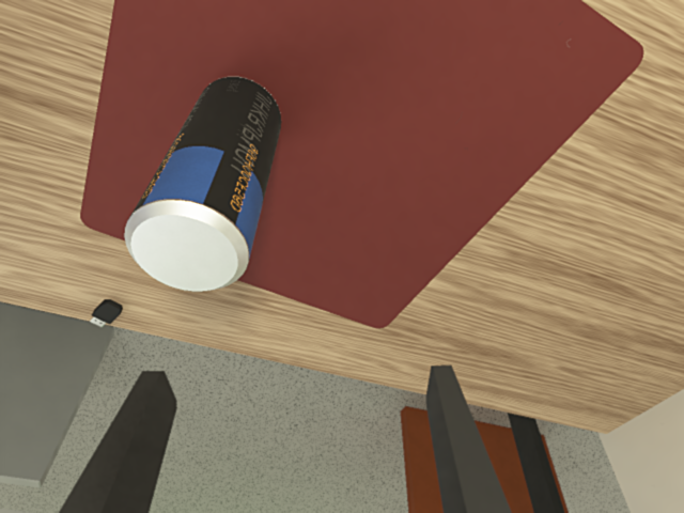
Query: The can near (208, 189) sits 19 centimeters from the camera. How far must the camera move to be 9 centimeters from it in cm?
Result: 10 centimeters
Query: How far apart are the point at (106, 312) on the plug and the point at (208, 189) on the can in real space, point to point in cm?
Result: 29.5 centimeters
